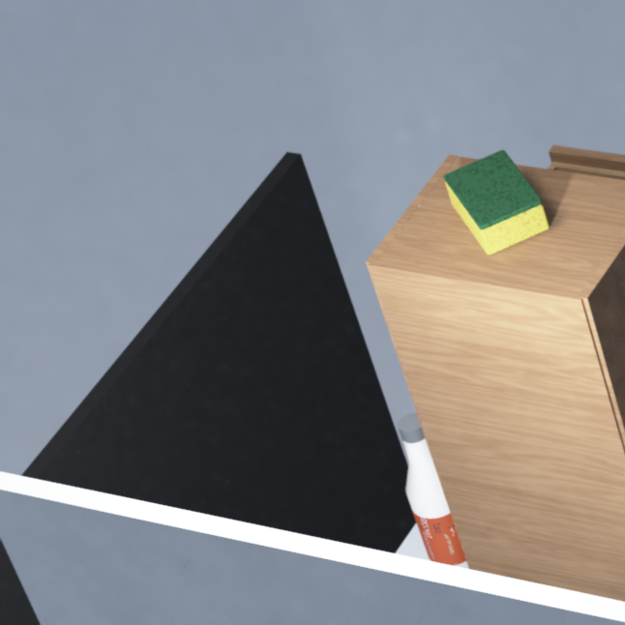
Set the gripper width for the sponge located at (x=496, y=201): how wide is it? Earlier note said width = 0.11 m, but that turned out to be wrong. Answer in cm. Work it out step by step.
Distance from the camera ≈ 316.8 cm
Edge pixels: (462, 217), (531, 186)
Span in the image = √((531 - 462)² + (217 - 186)²) = 76 px
Focal length ≈ 3120 px
Physical span = distance from the camera × span in the image / focal length = 316.8 × 76 / 3120 = 7.7 cm
